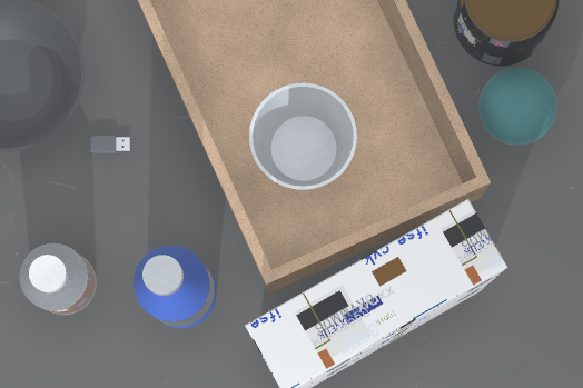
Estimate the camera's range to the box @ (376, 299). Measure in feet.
5.2 feet
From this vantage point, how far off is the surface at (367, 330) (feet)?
5.2 feet
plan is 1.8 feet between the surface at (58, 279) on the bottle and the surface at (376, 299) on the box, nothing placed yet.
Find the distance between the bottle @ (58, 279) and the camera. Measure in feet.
5.8 feet
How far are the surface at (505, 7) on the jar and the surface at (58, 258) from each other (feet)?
1.4 feet
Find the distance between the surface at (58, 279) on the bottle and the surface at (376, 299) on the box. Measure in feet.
1 foot
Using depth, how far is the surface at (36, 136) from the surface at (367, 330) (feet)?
1.4 feet
